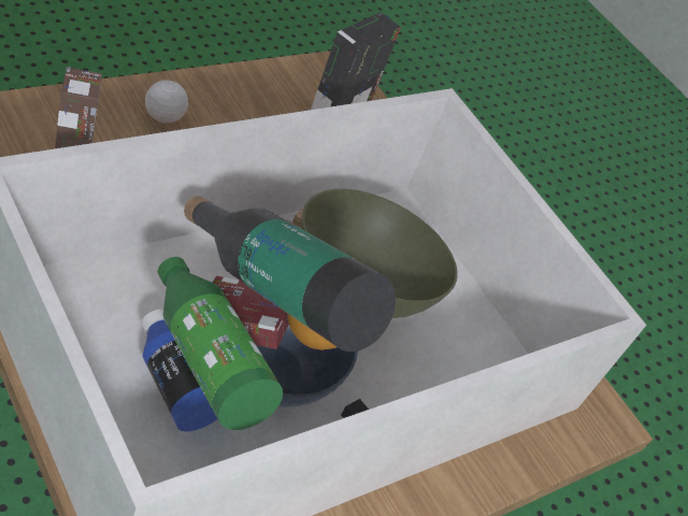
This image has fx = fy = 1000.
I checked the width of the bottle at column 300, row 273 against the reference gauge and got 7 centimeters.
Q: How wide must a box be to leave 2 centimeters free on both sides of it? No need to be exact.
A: 11 centimeters
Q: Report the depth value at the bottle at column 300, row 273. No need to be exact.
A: approximately 86 centimeters
